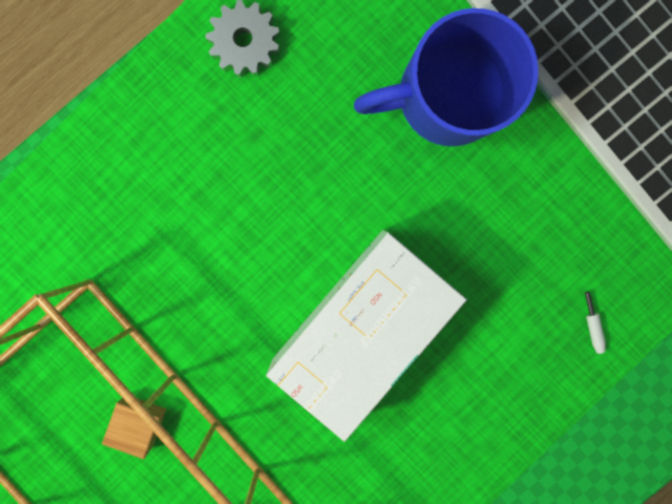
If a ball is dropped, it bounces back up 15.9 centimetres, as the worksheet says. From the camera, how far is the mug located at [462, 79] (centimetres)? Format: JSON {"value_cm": 69.4}
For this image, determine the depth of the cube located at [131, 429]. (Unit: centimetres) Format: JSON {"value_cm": 67.8}
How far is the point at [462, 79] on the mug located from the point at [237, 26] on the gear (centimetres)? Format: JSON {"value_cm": 16.8}
